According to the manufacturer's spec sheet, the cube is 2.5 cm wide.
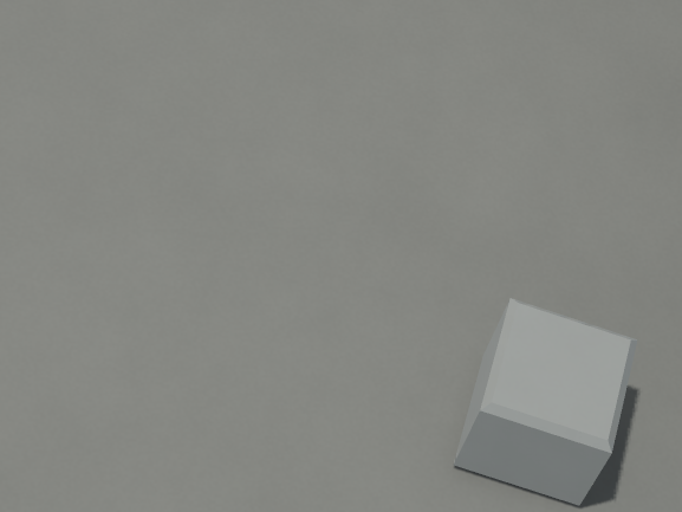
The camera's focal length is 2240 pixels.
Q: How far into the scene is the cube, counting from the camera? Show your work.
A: Physical span = 2.5 cm (as stated)
Edges: (476, 379), (617, 425)
Span in the image = sqrt((617 - 476)^2 + (425 - 379)^2) = 148 px
Distance from the camera = focal length * physical span / span in the image = 2240 * 2.5 / 148 = 37.8 cm
